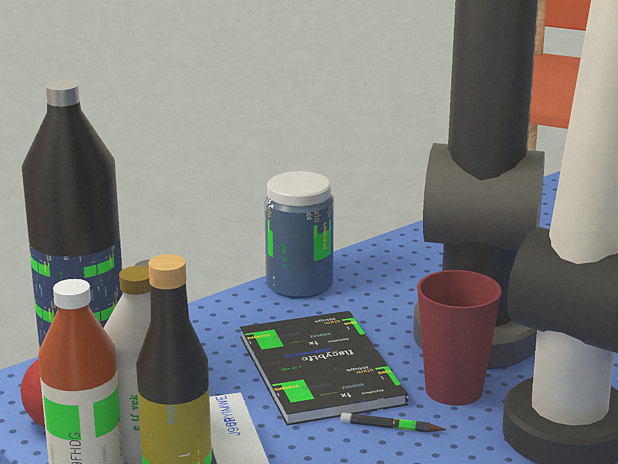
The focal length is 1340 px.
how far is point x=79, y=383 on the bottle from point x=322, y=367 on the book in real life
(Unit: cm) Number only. 32
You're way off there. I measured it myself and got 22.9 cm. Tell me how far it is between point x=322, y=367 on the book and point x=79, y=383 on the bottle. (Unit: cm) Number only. 22.9
